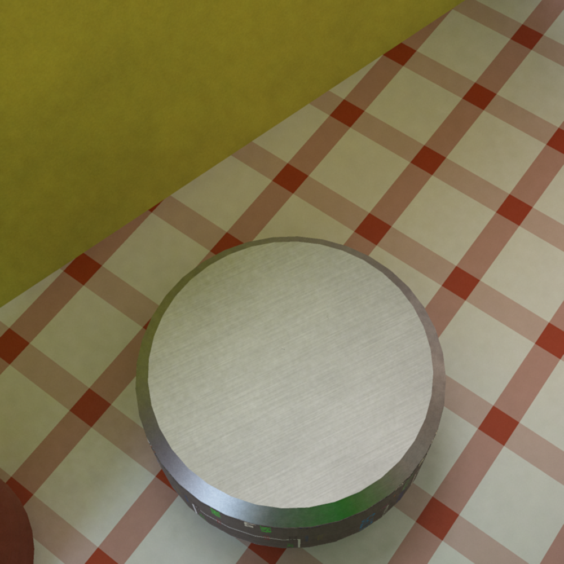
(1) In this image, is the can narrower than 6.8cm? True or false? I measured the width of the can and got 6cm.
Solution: True.
